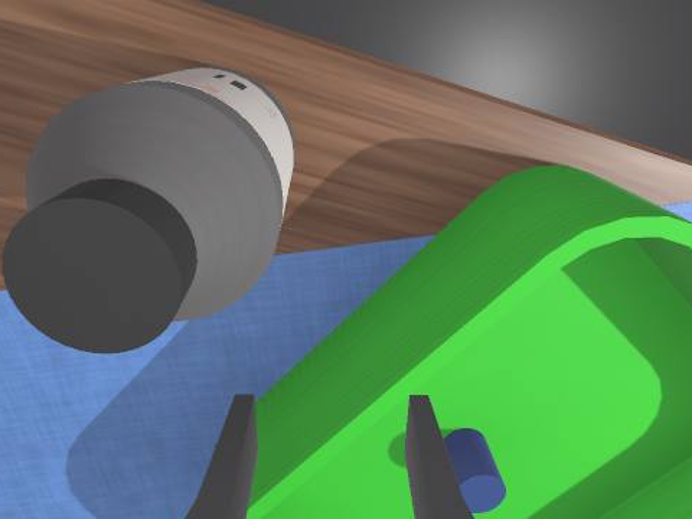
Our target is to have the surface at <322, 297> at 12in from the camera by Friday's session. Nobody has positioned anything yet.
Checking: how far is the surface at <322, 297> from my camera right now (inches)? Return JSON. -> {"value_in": 9.1}
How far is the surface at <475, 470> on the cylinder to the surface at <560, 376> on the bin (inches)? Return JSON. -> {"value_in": 2.4}
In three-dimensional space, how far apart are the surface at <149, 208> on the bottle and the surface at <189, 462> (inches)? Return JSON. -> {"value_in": 8.3}
